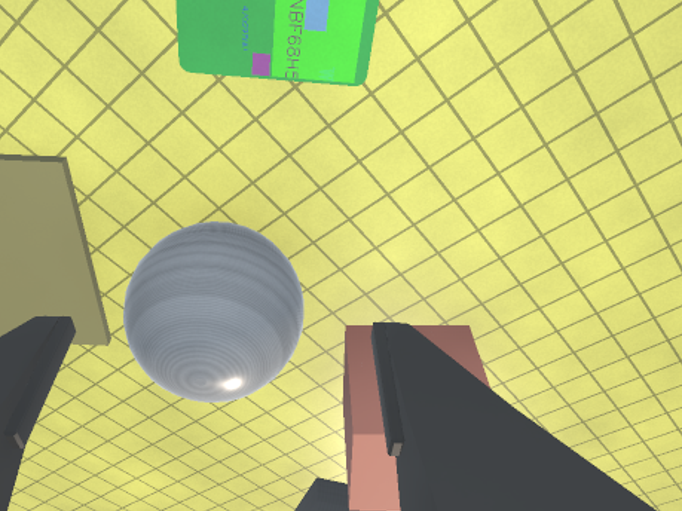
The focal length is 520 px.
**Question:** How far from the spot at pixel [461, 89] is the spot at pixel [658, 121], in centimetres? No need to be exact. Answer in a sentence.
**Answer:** A straight line from the spot at pixel [658, 121] to the spot at pixel [461, 89] would be 6 centimetres long.

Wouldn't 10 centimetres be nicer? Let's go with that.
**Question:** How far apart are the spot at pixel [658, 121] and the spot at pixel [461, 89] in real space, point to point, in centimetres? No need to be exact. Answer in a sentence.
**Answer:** The direct distance between the spot at pixel [658, 121] and the spot at pixel [461, 89] works out to 6 centimetres.

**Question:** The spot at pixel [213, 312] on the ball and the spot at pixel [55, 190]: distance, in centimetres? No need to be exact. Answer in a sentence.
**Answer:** The spot at pixel [213, 312] on the ball and the spot at pixel [55, 190] are 7 centimetres apart.

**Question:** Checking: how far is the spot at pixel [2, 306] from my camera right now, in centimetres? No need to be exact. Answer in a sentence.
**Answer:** The distance from the camera to the spot at pixel [2, 306] is 19 centimetres.

